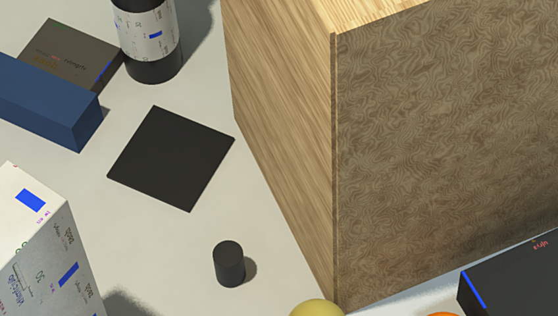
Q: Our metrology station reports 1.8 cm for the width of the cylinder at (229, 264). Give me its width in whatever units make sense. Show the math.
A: True size = 1.8 cm (from the question)
There's nothing to calculate: the width is 1.8 cm.
